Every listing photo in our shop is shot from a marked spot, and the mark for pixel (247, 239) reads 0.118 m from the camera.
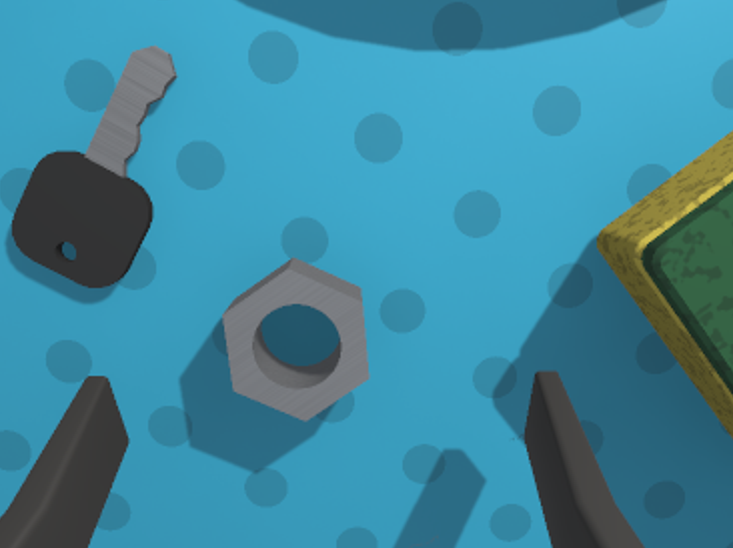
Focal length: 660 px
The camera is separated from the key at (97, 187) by 0.113 m.
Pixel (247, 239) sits 0.118 m from the camera.
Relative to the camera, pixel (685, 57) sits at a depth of 0.115 m.
